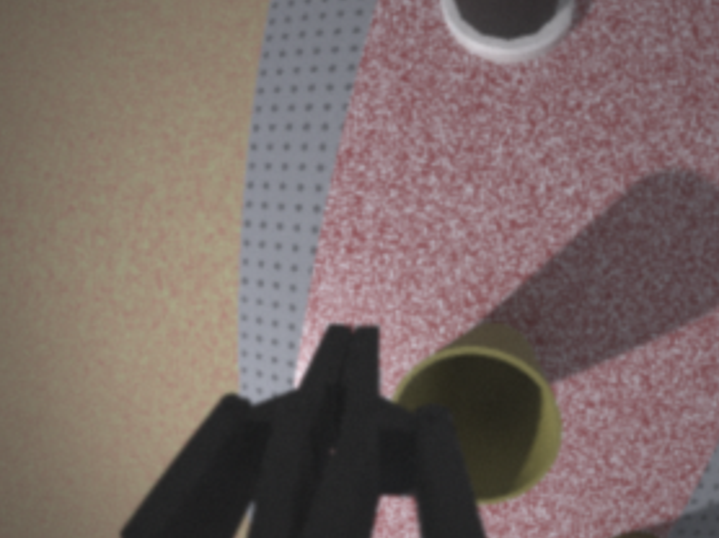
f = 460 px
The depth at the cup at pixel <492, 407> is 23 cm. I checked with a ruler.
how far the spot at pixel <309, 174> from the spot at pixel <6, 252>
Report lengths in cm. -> 157.3 cm
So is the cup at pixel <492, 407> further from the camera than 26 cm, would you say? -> Nope
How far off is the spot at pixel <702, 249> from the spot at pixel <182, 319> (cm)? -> 96.6 cm
